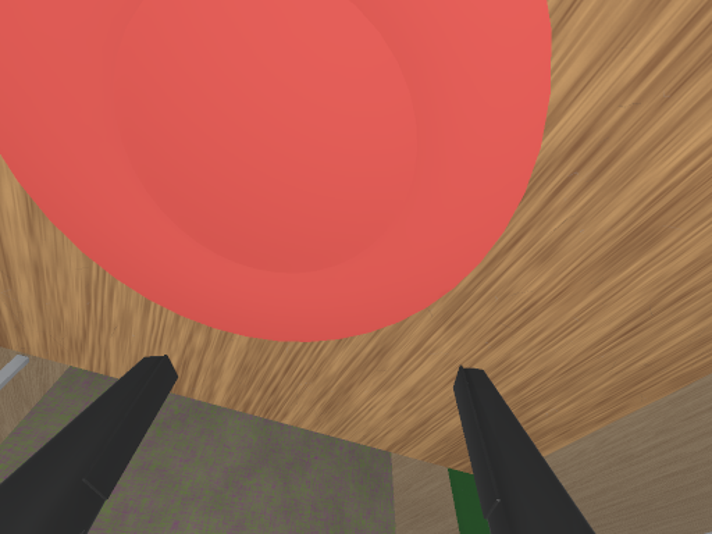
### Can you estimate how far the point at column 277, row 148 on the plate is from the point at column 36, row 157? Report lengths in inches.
around 4.5 inches

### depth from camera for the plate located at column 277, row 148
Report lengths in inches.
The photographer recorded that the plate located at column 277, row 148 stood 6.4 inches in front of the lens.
6.4 inches

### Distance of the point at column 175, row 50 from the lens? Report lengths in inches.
around 5.5 inches

